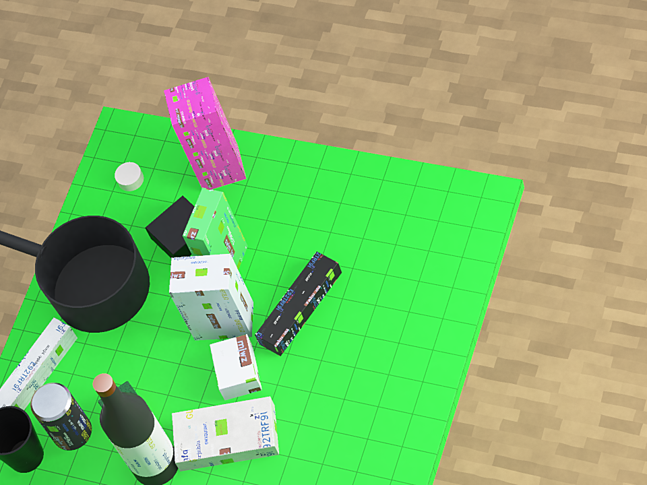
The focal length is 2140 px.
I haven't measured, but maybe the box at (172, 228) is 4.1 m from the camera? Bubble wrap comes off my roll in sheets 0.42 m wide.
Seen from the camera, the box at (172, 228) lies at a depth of 3.52 m.
